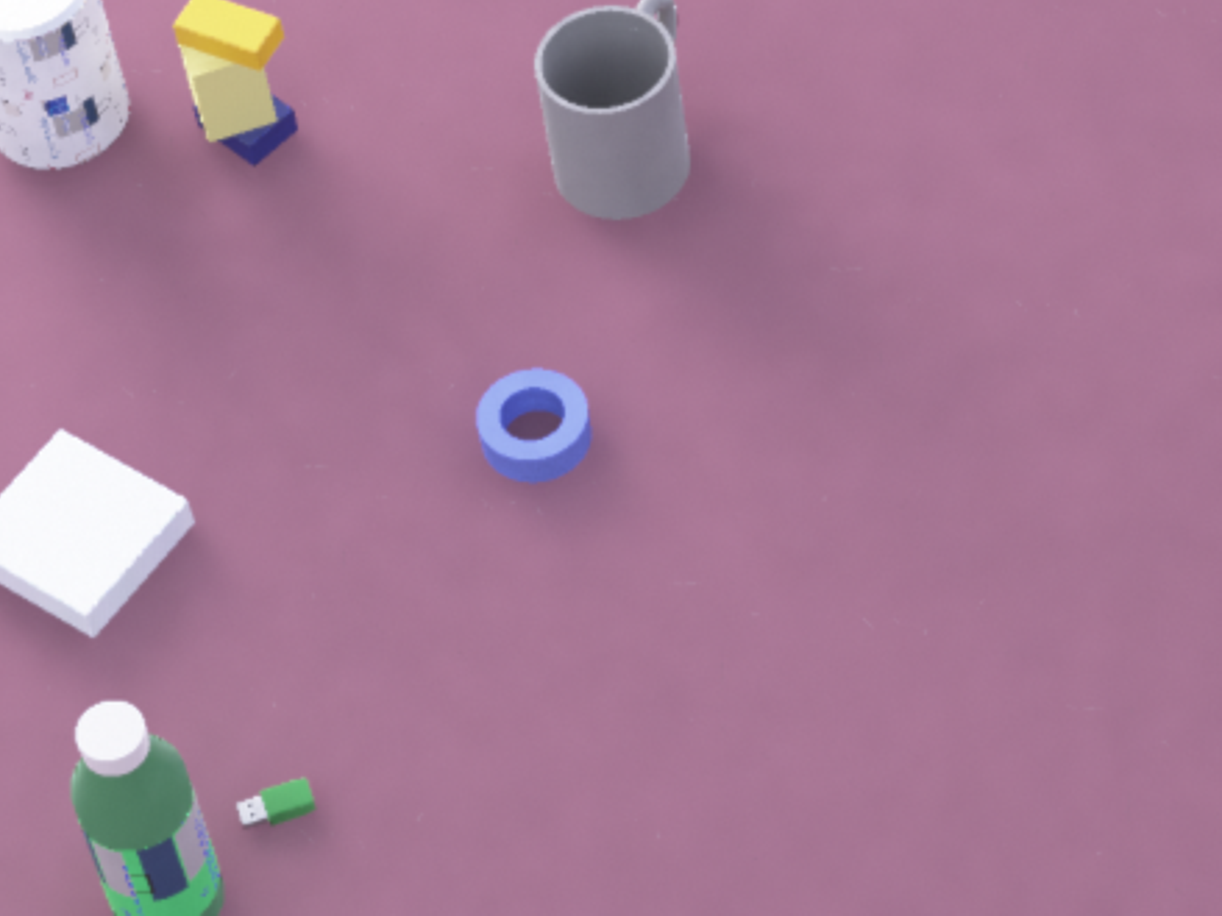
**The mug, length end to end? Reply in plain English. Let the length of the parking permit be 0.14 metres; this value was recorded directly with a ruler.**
The overall length of the mug works out to 0.11 metres.

